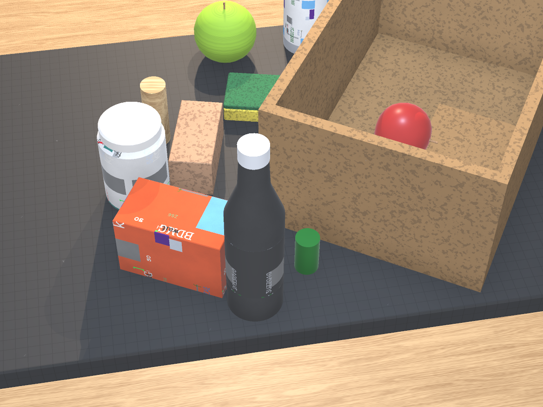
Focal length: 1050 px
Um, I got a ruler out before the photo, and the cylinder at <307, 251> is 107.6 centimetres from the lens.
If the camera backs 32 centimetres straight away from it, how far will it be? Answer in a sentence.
That would be 139.6 centimetres.
